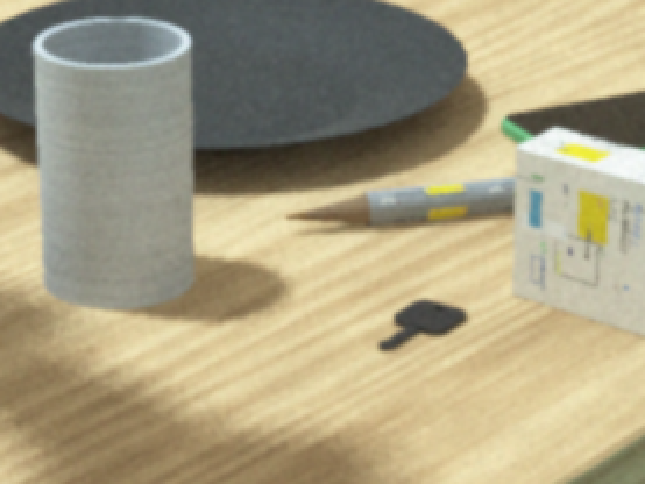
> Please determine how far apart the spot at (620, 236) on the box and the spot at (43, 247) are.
The segment joining the spot at (620, 236) on the box and the spot at (43, 247) has a length of 0.246 m.
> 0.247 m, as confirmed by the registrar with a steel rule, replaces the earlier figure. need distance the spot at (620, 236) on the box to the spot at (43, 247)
The straight-line distance between the spot at (620, 236) on the box and the spot at (43, 247) is 0.247 m.
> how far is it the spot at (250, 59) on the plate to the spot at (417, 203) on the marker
Going straight from the spot at (250, 59) on the plate to the spot at (417, 203) on the marker covers 0.237 m.
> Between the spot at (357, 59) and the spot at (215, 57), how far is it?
Measured point to point, the spot at (215, 57) and the spot at (357, 59) are 0.077 m apart.
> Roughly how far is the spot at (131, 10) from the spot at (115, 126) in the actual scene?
The Euclidean distance from the spot at (131, 10) to the spot at (115, 126) measures 0.366 m.
